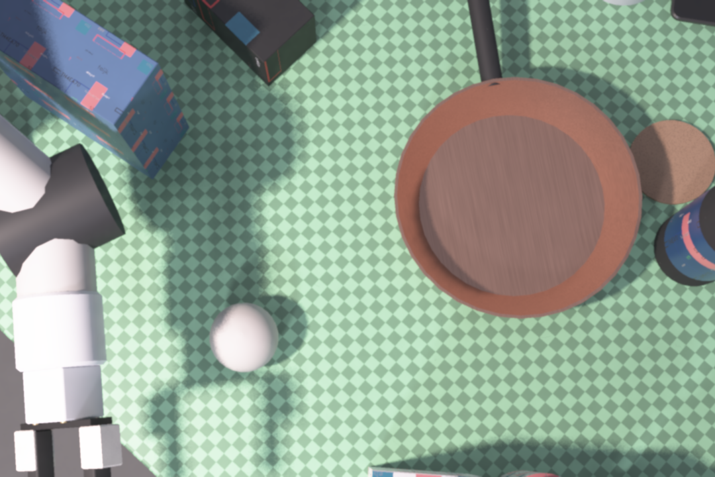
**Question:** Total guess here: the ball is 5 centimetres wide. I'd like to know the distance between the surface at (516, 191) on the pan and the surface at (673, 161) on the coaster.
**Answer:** 16 centimetres

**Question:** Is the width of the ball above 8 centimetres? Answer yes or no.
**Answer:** no

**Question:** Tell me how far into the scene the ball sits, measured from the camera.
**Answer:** 108 centimetres

